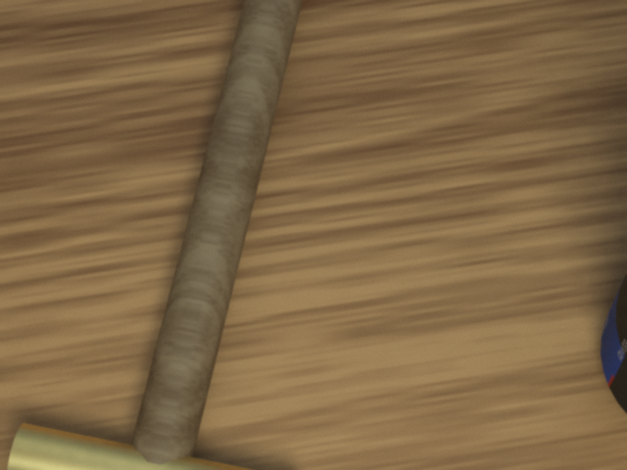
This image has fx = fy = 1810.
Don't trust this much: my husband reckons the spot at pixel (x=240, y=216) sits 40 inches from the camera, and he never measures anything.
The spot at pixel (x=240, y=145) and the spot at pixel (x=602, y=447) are 8 inches apart.
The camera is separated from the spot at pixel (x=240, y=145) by 29 inches.
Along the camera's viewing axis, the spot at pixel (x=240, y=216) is 29 inches out.
